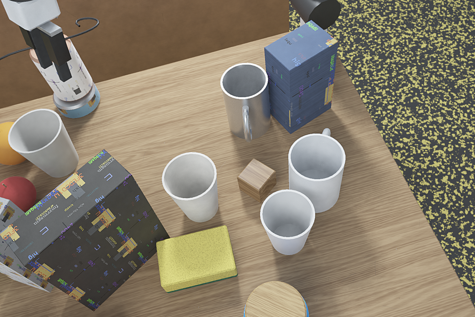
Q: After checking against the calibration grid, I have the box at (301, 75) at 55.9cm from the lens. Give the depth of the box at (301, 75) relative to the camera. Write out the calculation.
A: Depth = 55.9 cm (your figure)
Answer: 55.9 cm
